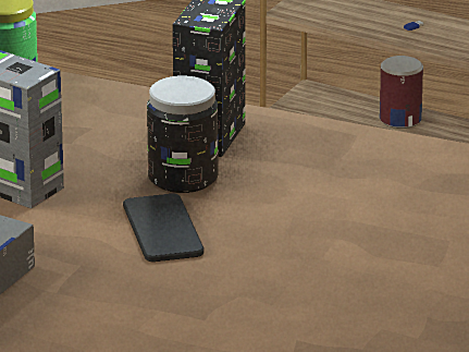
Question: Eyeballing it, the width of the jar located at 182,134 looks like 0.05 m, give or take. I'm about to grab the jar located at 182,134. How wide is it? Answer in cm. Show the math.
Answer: Depth ≈ 339.8 cm
Opposite edges: (147, 134), (217, 134)
Apparent size = 217 - 147 = 70 px
Focal length ≈ 2890 px
Physical size = depth · apparent size / focal length = 339.8 · 70 / 2890 = 8.2 cm
